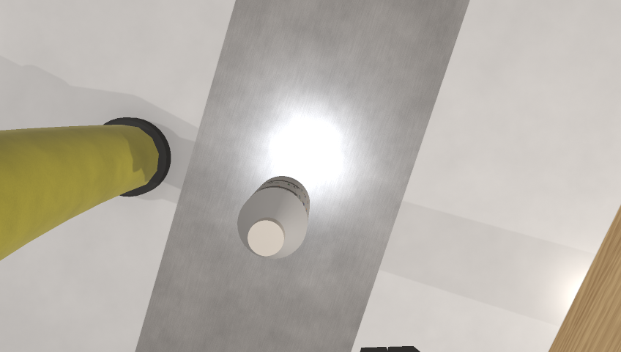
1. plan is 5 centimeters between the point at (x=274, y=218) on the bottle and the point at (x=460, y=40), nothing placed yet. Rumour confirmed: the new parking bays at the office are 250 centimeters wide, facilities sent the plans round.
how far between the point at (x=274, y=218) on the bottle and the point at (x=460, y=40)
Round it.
approx. 30 centimeters
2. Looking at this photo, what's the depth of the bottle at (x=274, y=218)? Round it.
approx. 43 centimeters
